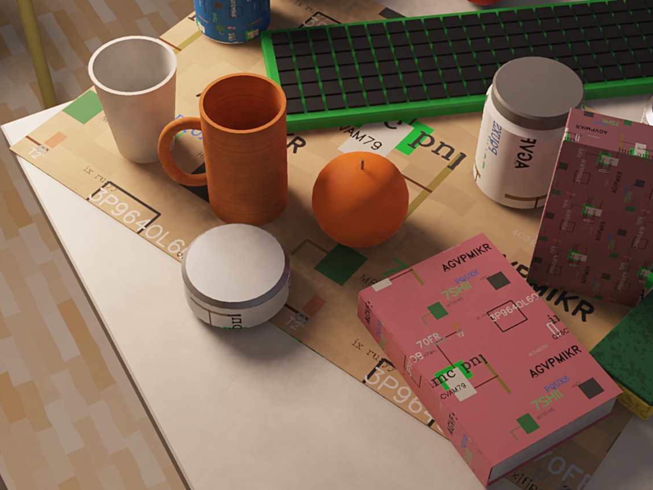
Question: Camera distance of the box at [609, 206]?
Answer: Approximately 77.3 centimetres.

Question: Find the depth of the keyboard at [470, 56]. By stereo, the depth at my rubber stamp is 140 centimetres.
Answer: That's 101.3 centimetres.

